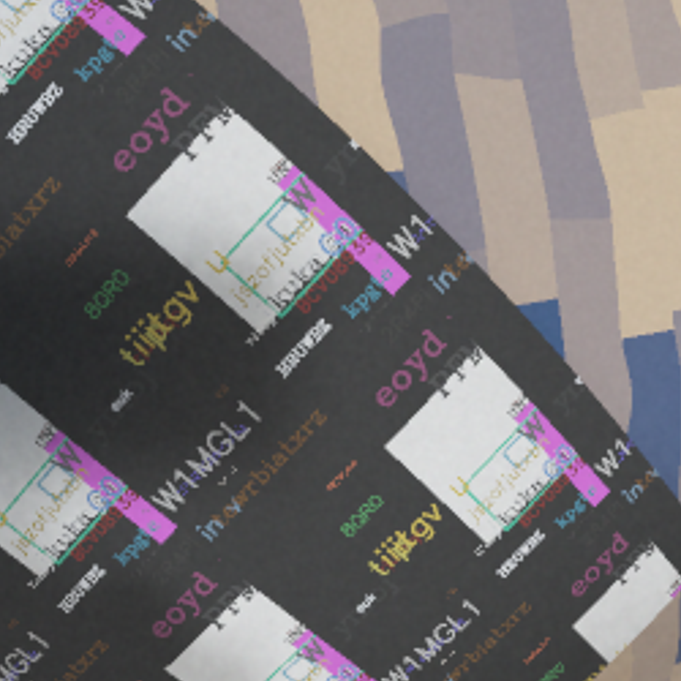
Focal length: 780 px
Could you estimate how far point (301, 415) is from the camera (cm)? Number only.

14.2

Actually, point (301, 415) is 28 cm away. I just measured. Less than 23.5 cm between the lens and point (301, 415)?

no

